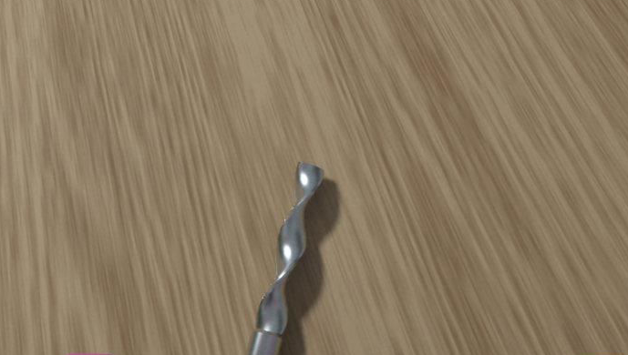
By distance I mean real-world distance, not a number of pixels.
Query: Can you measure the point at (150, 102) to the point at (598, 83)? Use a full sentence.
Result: From the point at (150, 102) to the point at (598, 83) it is 7.6 inches.
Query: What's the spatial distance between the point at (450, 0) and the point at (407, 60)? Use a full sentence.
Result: The segment joining the point at (450, 0) and the point at (407, 60) has a length of 1.5 inches.
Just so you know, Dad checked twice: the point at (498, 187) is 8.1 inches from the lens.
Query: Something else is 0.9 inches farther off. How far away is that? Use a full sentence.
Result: Going by the figure you gave, it's 9 inches.
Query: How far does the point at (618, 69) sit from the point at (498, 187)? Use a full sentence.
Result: Measured in 3D, the distance from the point at (498, 187) to the point at (618, 69) is 3.3 inches.
